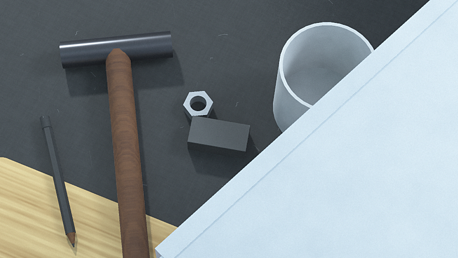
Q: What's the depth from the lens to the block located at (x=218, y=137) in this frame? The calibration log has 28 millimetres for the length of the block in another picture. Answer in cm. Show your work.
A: Real size ≈ 5.7 cm
Edge pixels: (189, 132), (248, 142)
Size in the image = √((248 - 189)² + (142 - 132)²) = 60 px
Focal length ≈ 970 px
Distance from the camera = focal length × real size / size in the image = 970 × 5.7 / 60 = 92.2 cm
